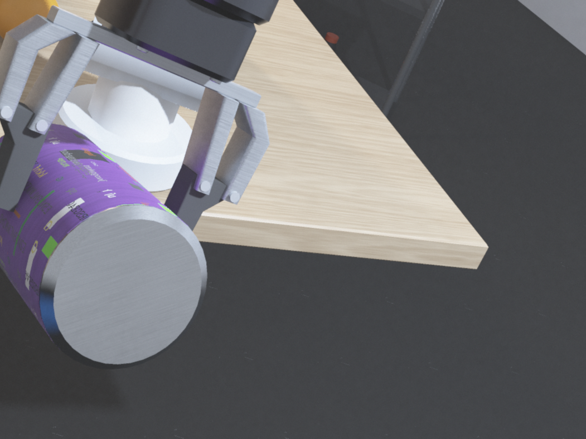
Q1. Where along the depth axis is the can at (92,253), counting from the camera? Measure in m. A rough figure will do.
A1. 0.46

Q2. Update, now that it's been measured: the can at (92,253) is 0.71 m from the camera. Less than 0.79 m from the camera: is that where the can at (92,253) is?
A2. Yes

